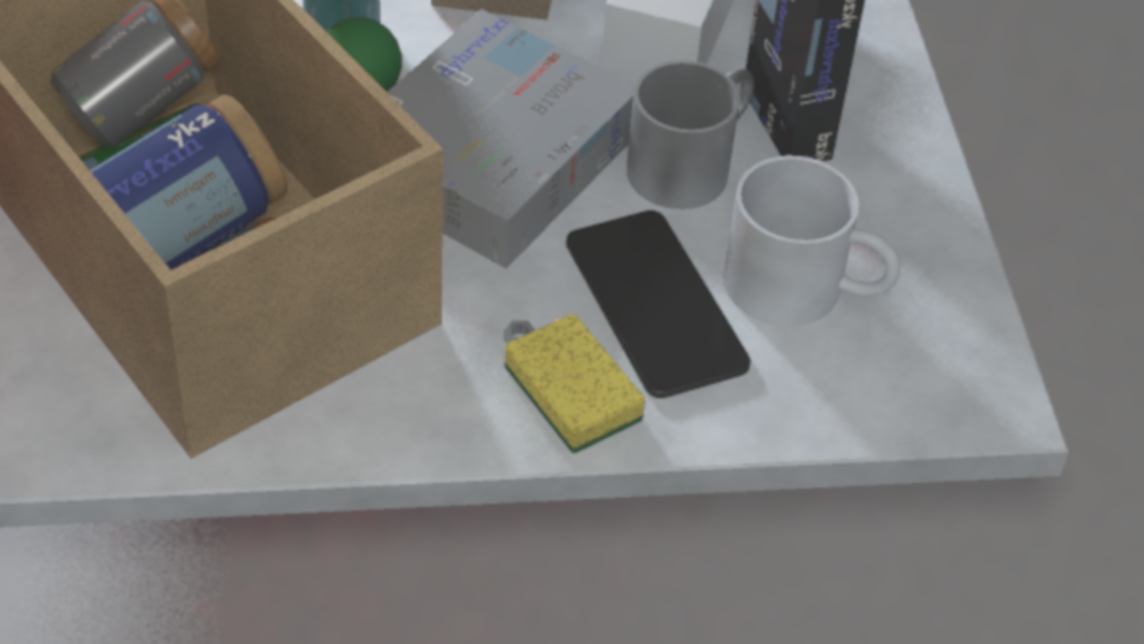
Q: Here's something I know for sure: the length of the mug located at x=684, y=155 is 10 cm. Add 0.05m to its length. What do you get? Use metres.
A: 0.15
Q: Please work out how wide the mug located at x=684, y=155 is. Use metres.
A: 0.07
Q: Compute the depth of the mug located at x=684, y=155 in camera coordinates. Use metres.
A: 1.29
